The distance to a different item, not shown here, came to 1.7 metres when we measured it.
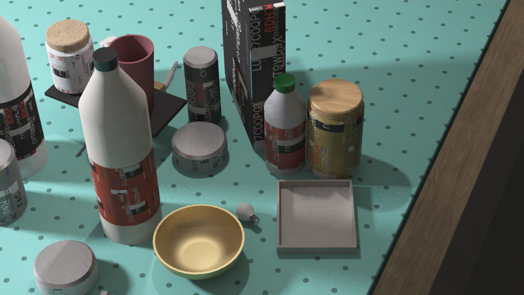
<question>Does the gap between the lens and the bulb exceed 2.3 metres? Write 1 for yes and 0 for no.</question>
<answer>0</answer>
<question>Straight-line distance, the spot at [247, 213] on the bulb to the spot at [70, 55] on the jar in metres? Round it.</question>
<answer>0.4 metres</answer>
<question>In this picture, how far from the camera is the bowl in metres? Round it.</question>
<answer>1.4 metres</answer>
